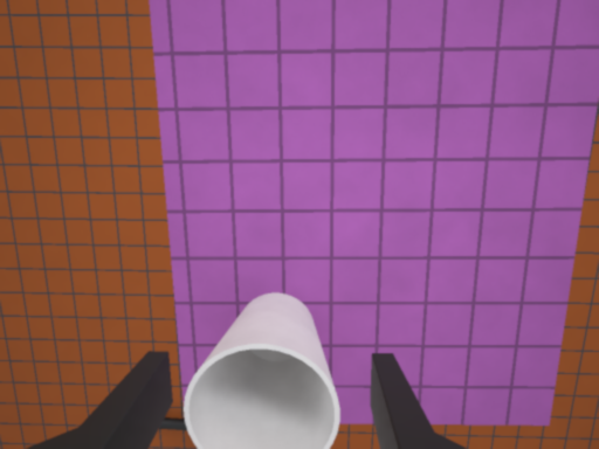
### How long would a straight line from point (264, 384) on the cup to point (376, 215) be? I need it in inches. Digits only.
6

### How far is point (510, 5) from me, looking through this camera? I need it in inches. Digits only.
11

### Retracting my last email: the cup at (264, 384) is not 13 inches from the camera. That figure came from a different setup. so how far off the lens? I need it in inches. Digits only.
12

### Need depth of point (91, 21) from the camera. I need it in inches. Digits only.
11

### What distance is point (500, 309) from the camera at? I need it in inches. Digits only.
13

